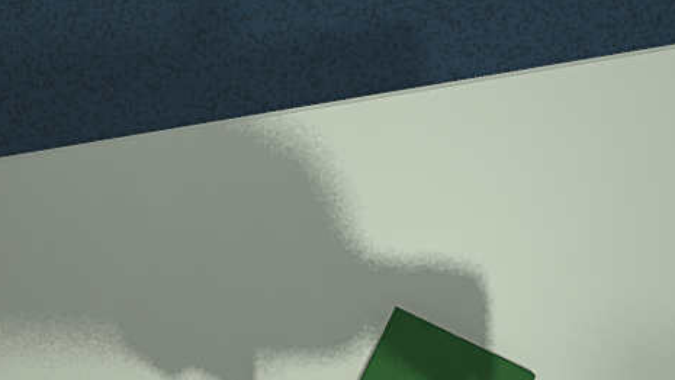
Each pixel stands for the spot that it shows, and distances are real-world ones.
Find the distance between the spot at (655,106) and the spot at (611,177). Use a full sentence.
The spot at (655,106) and the spot at (611,177) are 1.2 inches apart.
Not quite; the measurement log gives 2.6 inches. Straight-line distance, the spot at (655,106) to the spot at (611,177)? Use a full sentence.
A straight line from the spot at (655,106) to the spot at (611,177) would be 2.6 inches long.
